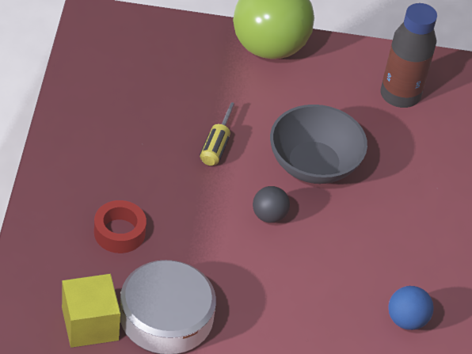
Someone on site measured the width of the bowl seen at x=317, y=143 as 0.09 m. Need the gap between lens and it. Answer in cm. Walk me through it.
Actual size ≈ 9.0 cm (given)
Edges: (271, 144), (367, 144)
Apparent size = 367 - 271 = 96 px
Focal length ≈ 1530 px
Distance = focal length * actual size / apparent size = 1530 * 9.0 / 96 = 143.4 cm
